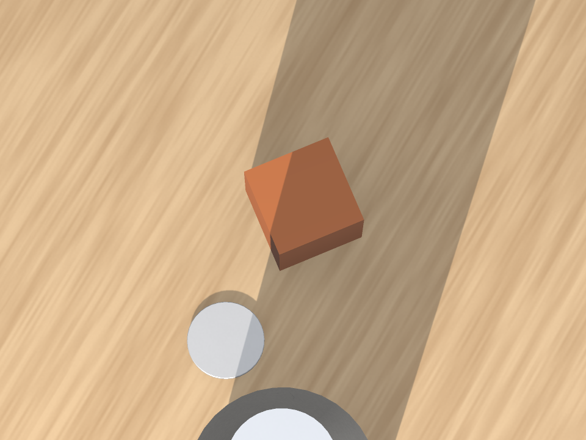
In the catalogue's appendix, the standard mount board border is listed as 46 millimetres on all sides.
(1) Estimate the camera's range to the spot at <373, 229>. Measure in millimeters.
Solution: About 866 millimetres
